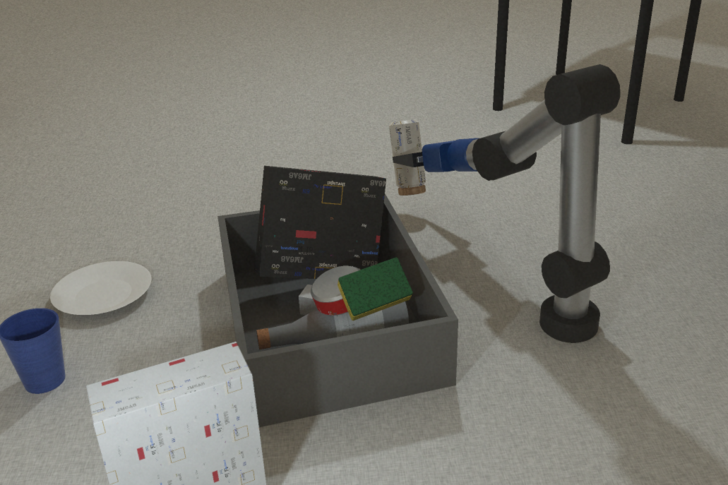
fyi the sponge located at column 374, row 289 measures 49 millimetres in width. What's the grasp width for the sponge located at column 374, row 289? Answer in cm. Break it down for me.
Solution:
Actual size ~ 4.9 cm (from the question)
Answer: 4.9 cm
